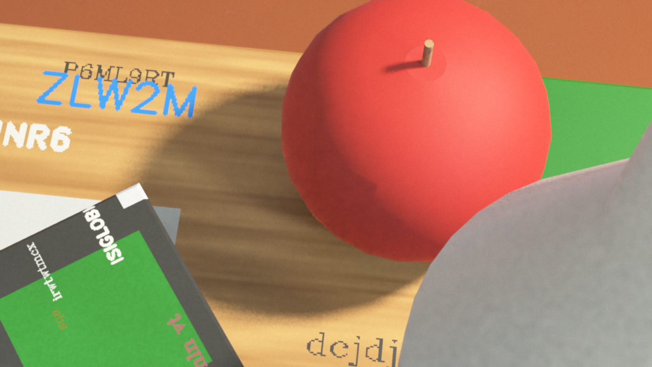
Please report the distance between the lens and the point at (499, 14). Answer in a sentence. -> Seen from the camera, the point at (499, 14) lies at a depth of 49.1 inches.
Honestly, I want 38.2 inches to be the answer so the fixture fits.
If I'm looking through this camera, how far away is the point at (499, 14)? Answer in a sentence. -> The point at (499, 14) has a depth from the camera of 49.1 inches.
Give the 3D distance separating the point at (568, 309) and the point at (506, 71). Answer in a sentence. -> The vector from the point at (568, 309) to the point at (506, 71) has a length of 8.3 inches.
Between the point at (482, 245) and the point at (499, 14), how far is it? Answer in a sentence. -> Measured point to point, the point at (499, 14) and the point at (482, 245) are 41.1 inches apart.
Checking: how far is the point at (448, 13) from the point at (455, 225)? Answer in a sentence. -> The straight-line distance between the point at (448, 13) and the point at (455, 225) is 2.4 inches.
